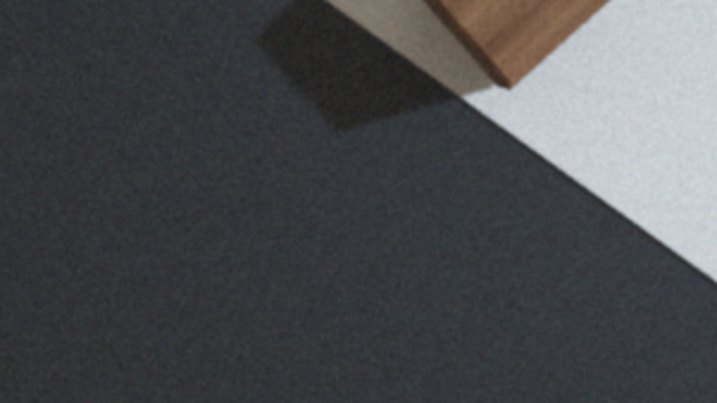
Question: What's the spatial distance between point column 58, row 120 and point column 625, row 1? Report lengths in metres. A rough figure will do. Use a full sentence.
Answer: A string stretched from point column 58, row 120 to point column 625, row 1 would measure 0.16 meters.

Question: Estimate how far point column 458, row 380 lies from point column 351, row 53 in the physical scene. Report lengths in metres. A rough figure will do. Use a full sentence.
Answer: Point column 351, row 53 and point column 458, row 380 are 0.1 meters apart.

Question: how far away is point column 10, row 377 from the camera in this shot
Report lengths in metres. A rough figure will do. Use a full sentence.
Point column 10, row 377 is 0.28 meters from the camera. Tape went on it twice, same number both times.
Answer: The z-distance from the camera to point column 10, row 377 is 0.28 meters.

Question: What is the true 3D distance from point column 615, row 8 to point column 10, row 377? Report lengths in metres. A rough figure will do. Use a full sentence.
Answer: A straight line from point column 615, row 8 to point column 10, row 377 would be 0.2 meters long.

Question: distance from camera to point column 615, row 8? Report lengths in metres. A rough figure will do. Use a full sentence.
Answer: Point column 615, row 8 has a depth from the camera of 0.26 meters.

